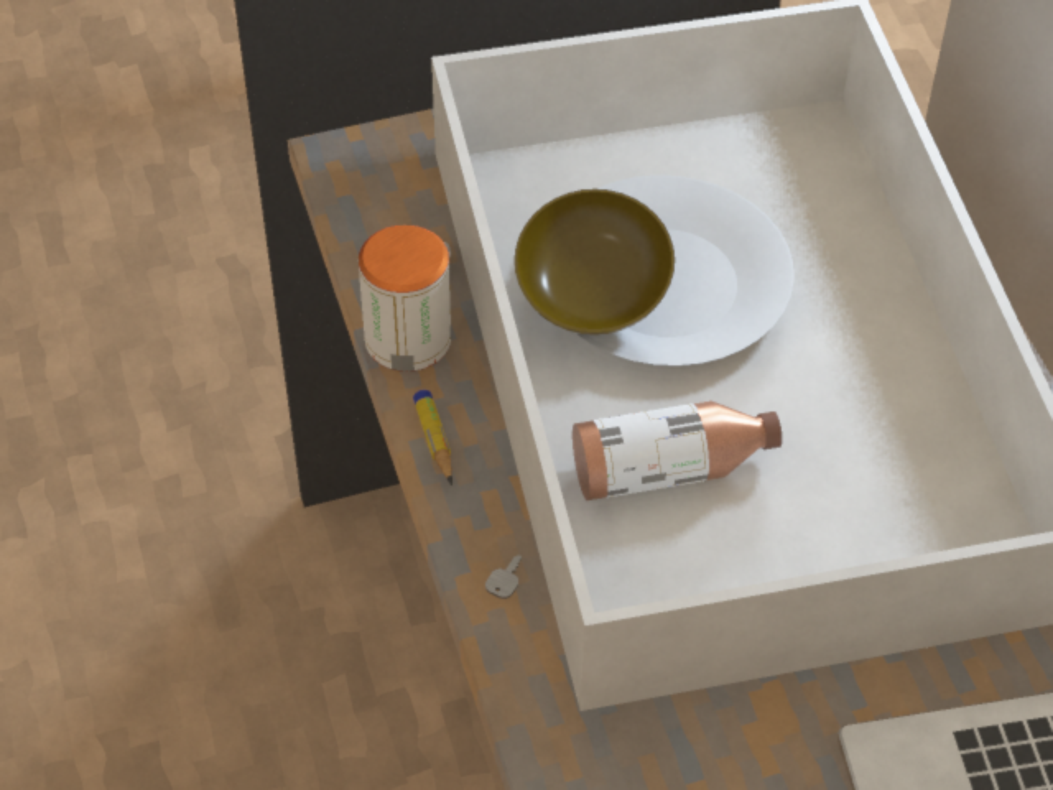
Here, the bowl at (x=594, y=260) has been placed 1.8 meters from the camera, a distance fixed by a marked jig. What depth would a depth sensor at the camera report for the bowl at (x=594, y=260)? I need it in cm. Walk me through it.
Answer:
Depth ≈ 180.0 cm (as stated)
So the depth is 180.0 cm.
